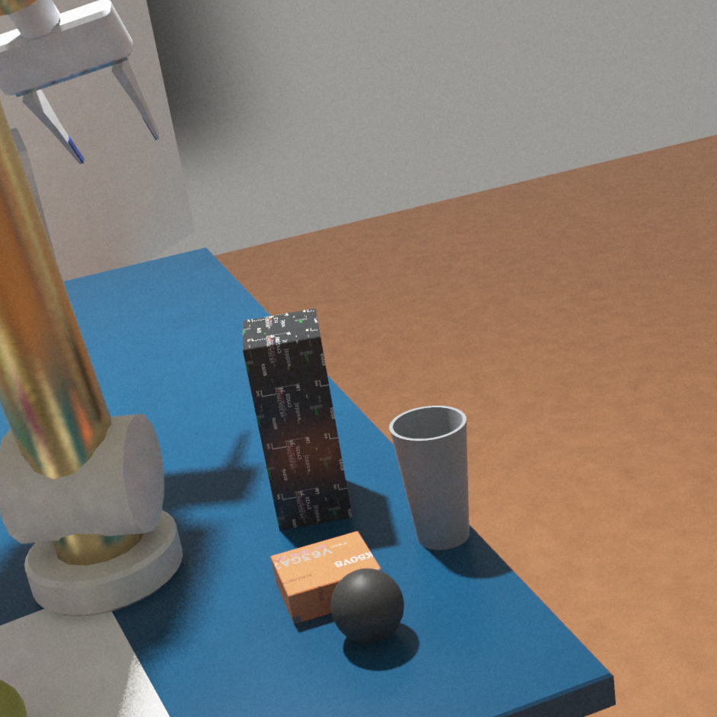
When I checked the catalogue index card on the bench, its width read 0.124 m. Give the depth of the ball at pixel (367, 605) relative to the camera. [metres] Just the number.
0.822

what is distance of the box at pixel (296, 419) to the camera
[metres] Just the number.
0.99

